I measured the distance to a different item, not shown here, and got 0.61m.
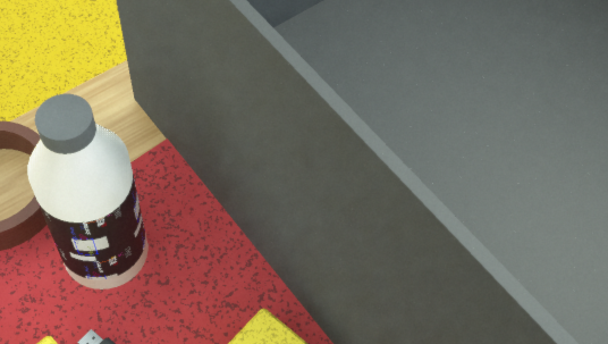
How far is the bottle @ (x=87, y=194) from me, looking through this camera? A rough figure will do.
The distance from the camera to the bottle @ (x=87, y=194) is 0.45m.

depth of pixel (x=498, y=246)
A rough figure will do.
Relative to the camera, pixel (x=498, y=246) sits at a depth of 0.58m.

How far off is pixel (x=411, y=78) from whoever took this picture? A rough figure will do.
The camera sees pixel (x=411, y=78) at a depth of 0.66m.

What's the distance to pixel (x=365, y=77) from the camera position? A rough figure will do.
The distance from the camera to pixel (x=365, y=77) is 0.65m.

